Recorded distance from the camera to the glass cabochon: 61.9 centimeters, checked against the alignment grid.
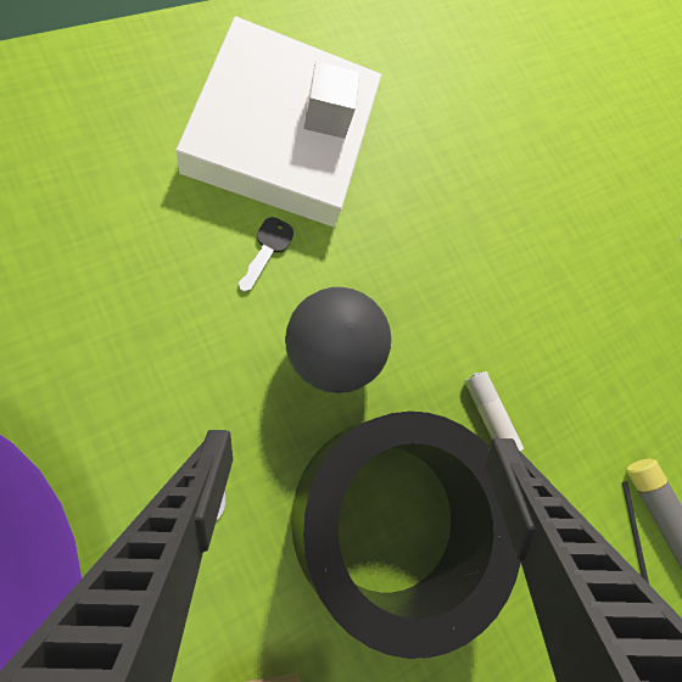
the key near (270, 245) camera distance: 29.2 centimeters
